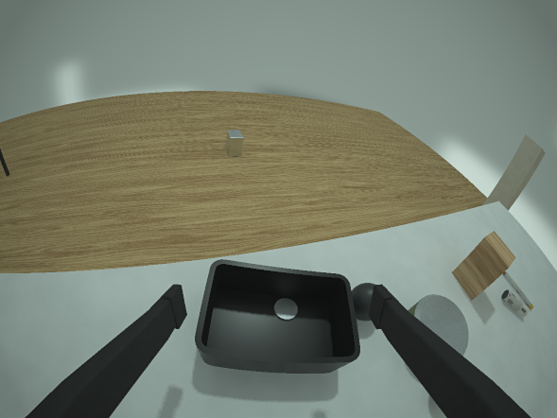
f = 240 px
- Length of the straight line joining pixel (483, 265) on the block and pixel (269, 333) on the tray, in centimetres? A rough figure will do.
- about 30 centimetres
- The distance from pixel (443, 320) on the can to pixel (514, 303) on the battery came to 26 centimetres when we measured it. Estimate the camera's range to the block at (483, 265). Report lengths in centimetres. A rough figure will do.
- about 26 centimetres
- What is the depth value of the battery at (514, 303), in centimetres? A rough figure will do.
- about 26 centimetres
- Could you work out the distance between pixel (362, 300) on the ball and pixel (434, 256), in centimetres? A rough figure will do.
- about 22 centimetres
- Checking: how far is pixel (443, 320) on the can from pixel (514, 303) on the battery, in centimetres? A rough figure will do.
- 26 centimetres
